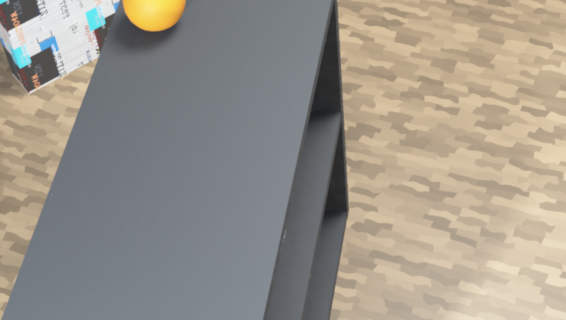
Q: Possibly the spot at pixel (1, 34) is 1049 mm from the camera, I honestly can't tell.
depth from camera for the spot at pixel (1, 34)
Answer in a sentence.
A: It's about 1749 mm away.
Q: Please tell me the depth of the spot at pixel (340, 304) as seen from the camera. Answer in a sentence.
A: The depth is 1527 mm.
